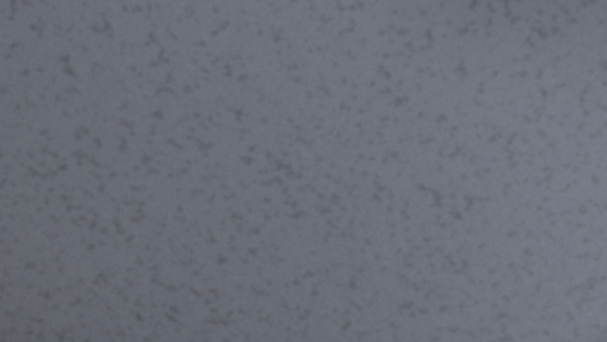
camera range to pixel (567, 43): 23cm
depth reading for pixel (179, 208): 28.1cm
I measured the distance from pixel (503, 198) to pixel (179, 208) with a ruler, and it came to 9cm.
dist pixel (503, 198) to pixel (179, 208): 9cm
